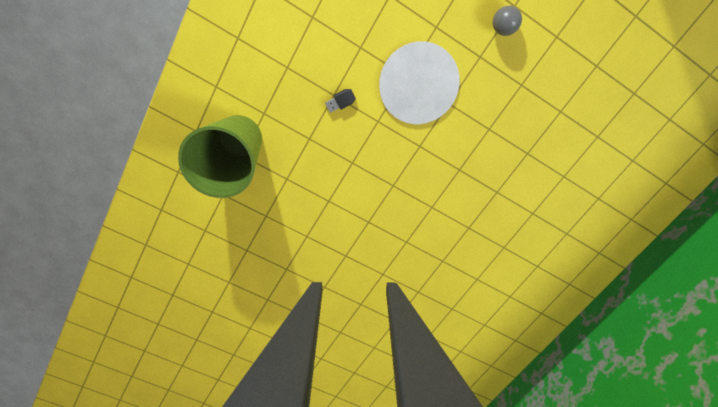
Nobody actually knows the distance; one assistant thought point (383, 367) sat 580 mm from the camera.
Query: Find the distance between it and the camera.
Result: About 628 mm.
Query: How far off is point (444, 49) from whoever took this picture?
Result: Point (444, 49) sits about 439 mm away.
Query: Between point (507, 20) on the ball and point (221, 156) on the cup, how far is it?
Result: It's about 327 mm.
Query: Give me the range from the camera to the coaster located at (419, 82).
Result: Estimated at 452 mm.
